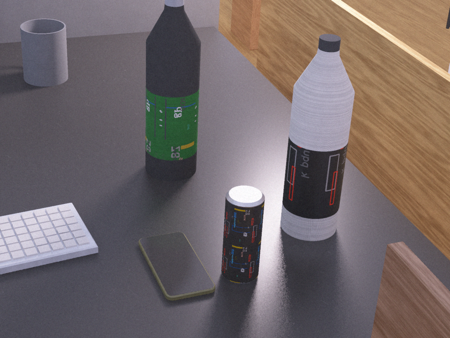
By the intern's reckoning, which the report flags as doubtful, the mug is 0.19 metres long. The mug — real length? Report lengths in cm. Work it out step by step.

Distance ≈ 173.6 cm
Endpoints: (42, 19), (45, 86)
Span in pixels = √((45 - 42)² + (86 - 19)²) = 67 px
Focal length ≈ 840 px
Real span = distance · span in pixels / focal length = 173.6 · 67 / 840 = 13.8 cm
